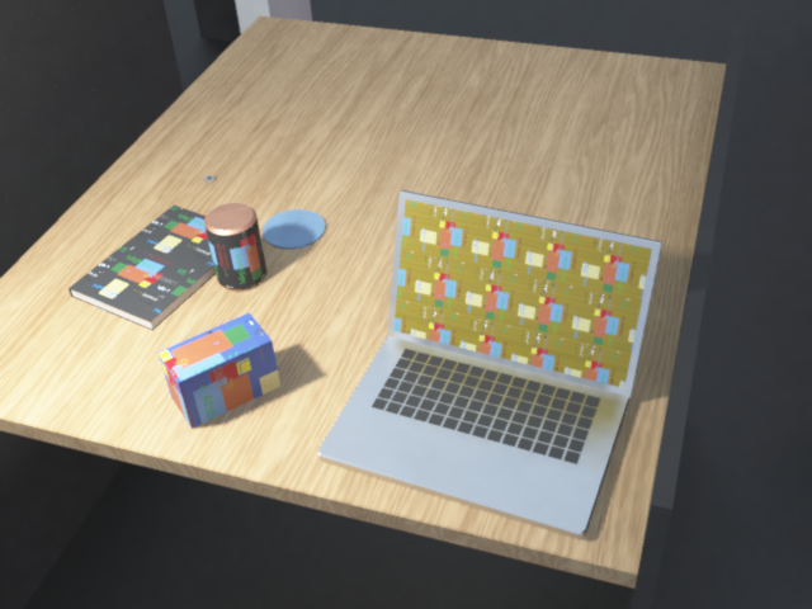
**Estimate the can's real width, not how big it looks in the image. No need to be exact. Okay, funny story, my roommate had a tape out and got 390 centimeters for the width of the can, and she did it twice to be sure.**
That 390 centimeters doesn't fit this picture. I'd estimate 7 centimeters.

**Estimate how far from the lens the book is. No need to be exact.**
143 centimeters

